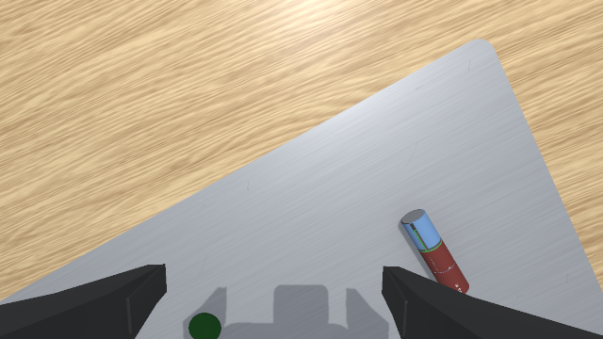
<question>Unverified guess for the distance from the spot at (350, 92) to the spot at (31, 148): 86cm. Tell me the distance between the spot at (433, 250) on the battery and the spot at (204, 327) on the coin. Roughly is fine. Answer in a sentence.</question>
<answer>My estimate is 18cm.</answer>
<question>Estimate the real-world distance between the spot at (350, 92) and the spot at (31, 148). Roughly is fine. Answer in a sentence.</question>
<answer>The distance is about 24cm.</answer>
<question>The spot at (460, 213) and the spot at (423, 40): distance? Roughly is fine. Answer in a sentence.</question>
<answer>The distance is about 13cm.</answer>
